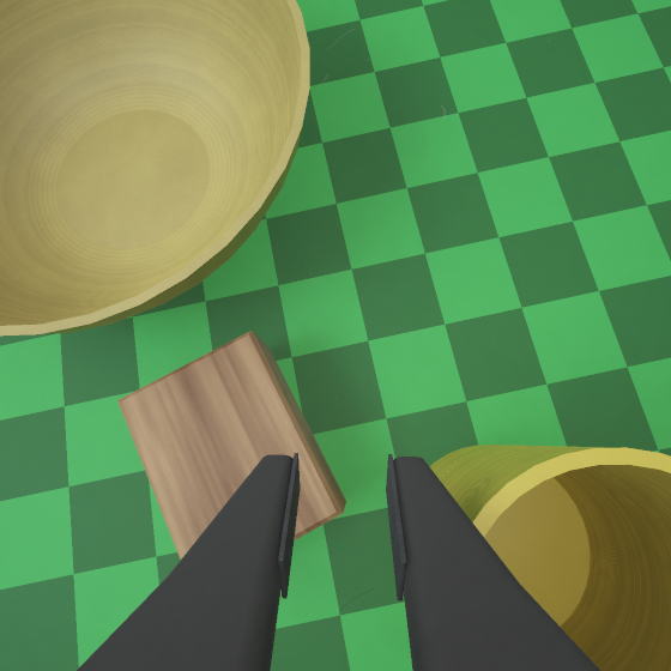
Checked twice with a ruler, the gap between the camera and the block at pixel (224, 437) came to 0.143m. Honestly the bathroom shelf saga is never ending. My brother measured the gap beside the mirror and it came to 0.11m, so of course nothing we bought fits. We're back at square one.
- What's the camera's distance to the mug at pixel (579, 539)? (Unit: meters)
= 0.155
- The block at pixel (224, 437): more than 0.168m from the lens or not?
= no
